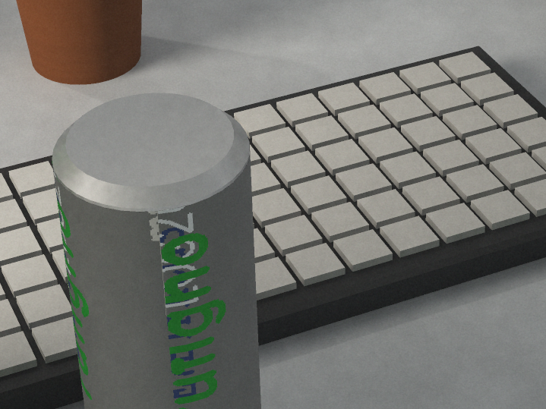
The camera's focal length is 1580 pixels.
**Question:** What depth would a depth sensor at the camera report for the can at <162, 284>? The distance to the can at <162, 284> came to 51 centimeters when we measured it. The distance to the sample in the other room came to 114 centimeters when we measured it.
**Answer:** It's 51 centimeters away.

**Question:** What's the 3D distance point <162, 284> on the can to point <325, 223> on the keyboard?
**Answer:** I get 21.2 centimeters.

